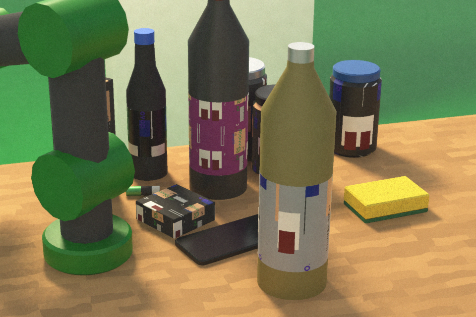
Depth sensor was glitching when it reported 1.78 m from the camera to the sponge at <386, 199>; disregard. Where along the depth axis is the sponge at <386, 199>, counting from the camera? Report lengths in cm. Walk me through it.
True size ≈ 11.7 cm
Edges: (346, 206), (426, 192)
Size in the image = √((426 − 346)² + (206 − 192)²) = 81 px
Focal length ≈ 940 px
Depth = focal length × true size / size in the image = 940 × 11.7 / 81 = 135.8 cm
